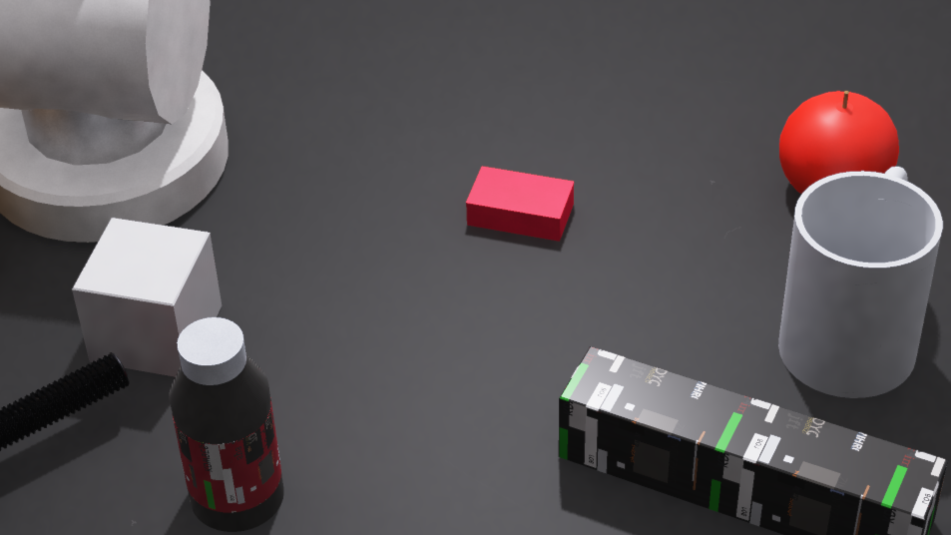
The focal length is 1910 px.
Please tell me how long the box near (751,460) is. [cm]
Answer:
about 17.6 cm
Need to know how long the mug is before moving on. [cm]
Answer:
about 11.1 cm
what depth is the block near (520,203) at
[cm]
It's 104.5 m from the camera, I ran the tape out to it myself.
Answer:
Roughly 104.5 cm. The 104.5 m figure must have the wrong number or unit.
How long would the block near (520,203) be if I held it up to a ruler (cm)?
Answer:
about 5.6 cm
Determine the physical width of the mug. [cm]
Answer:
about 6.6 cm
